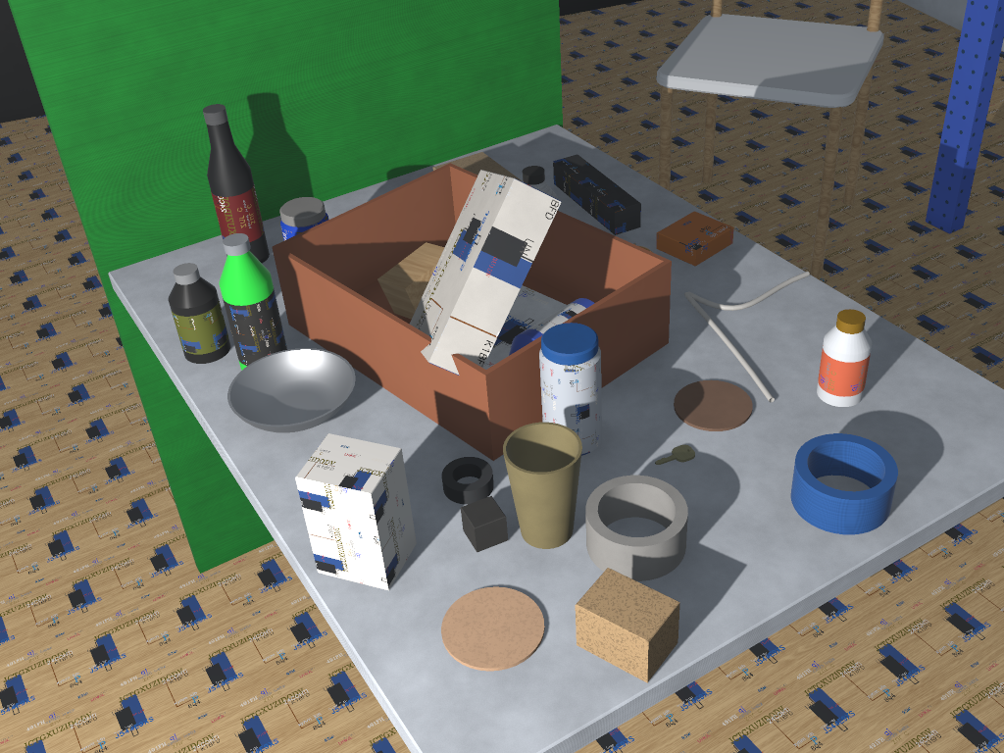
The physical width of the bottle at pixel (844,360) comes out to 0.051m.
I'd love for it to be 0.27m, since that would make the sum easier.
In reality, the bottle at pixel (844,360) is 0.051m wide.
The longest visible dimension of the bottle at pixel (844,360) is 0.115m.
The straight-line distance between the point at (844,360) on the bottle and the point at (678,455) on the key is 0.213m.
